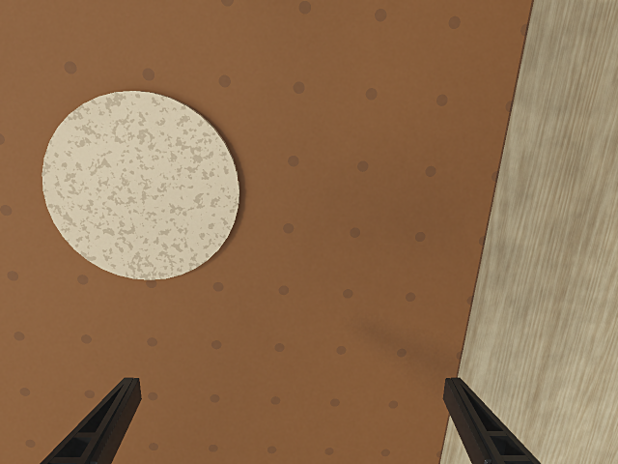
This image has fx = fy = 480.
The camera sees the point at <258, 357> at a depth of 0.262 m.
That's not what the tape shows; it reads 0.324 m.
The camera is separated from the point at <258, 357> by 0.324 m.
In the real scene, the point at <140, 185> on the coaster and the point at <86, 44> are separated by 0.08 m, point to point.
